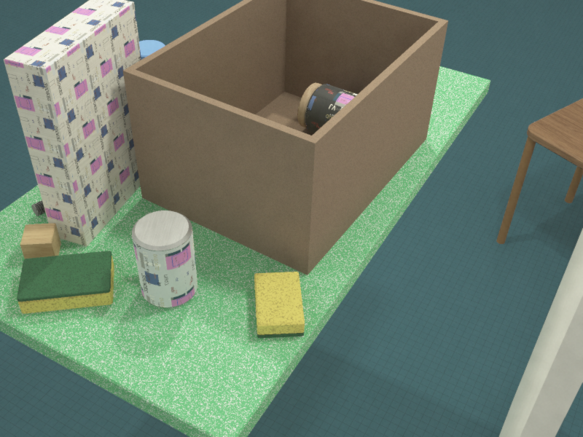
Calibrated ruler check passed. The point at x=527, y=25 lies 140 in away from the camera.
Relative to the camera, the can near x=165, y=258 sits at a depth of 32 in.
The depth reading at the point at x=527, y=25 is 140 in.
